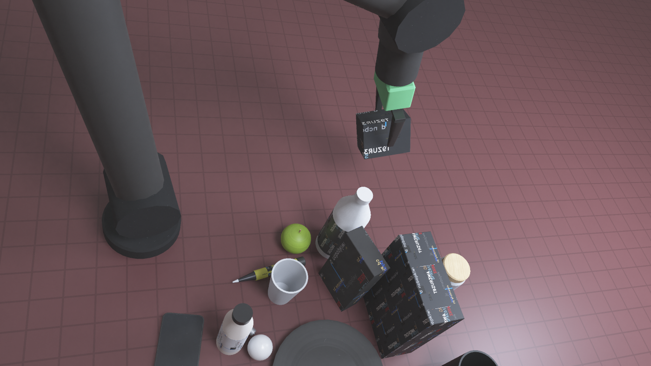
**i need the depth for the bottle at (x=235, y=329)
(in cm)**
76.2

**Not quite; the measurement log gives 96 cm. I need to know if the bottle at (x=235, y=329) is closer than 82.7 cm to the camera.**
No.

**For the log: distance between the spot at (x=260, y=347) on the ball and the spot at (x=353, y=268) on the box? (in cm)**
25.7

